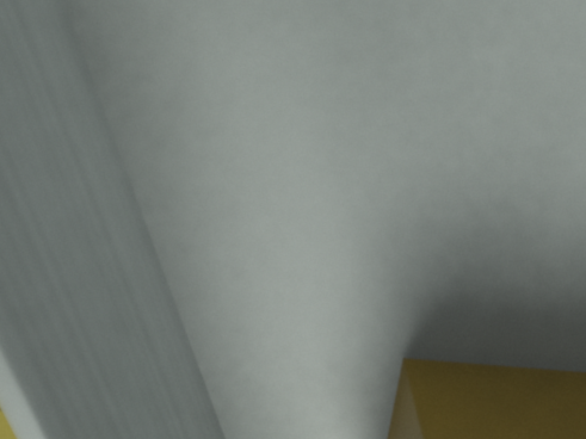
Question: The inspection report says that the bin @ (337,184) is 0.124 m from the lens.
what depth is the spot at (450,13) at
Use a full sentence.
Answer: Relative to the camera, the spot at (450,13) sits at a depth of 0.112 m.

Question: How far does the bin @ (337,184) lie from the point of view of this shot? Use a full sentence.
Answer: The distance between the lens and the bin @ (337,184) is 0.124 m.

